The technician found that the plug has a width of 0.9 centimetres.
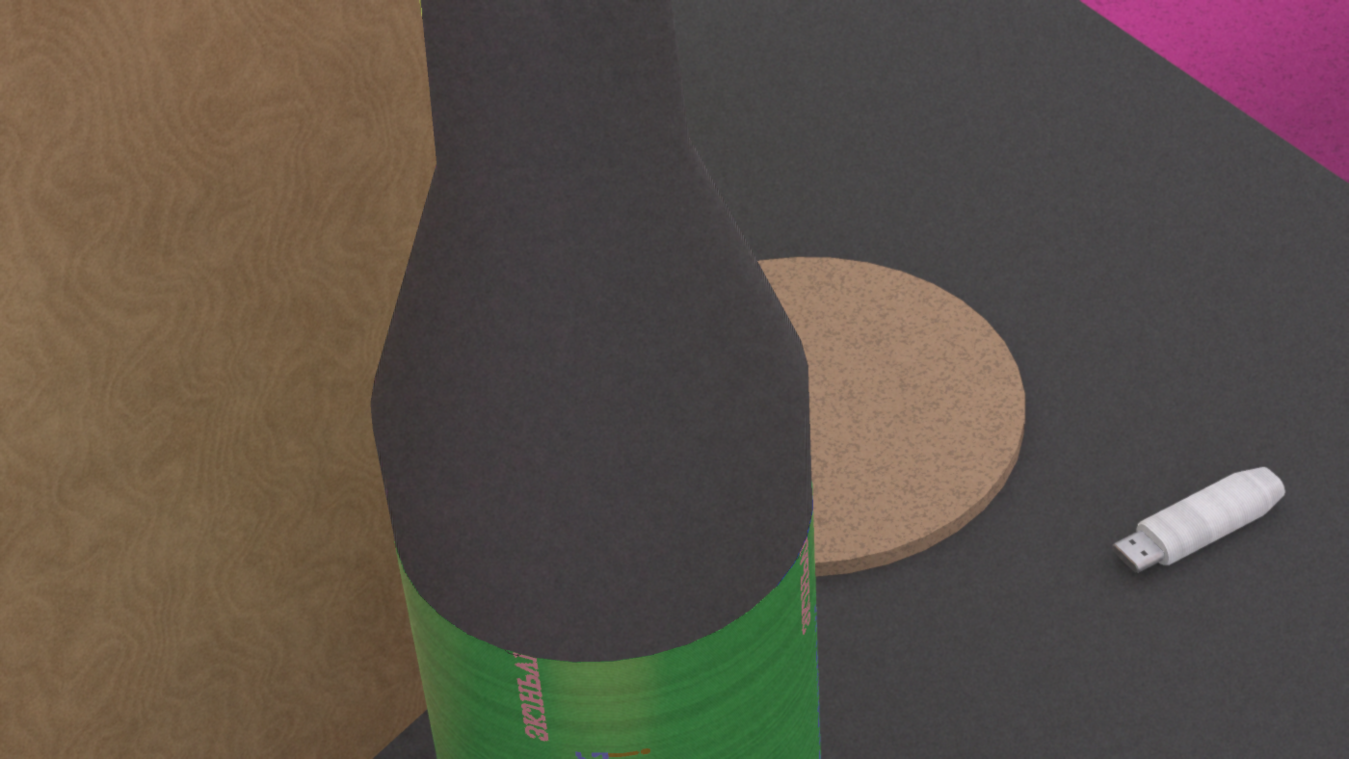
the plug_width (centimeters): 0.9
